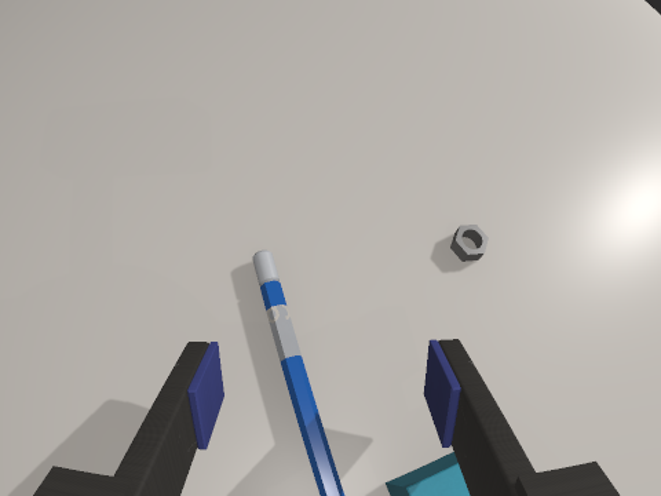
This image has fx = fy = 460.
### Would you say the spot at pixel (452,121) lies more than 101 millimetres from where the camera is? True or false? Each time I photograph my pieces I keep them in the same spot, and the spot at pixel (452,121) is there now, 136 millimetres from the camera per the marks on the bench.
true

